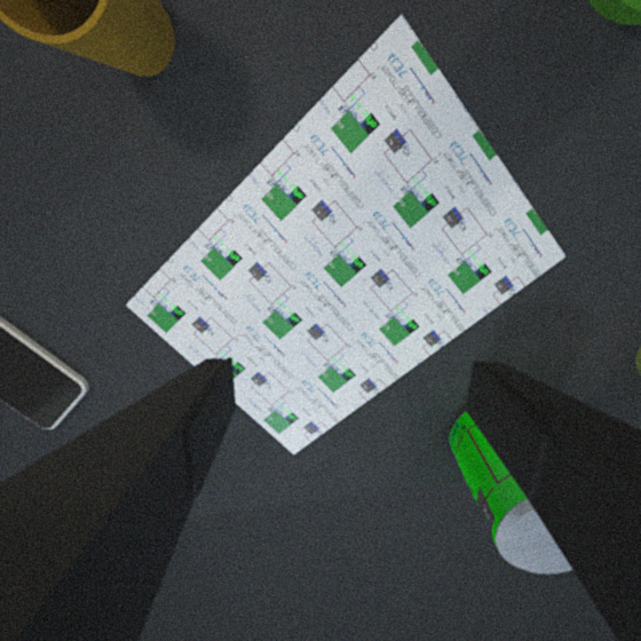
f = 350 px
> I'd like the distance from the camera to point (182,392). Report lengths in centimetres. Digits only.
8.3
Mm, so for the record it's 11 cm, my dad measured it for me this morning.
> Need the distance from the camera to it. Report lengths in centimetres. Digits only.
11
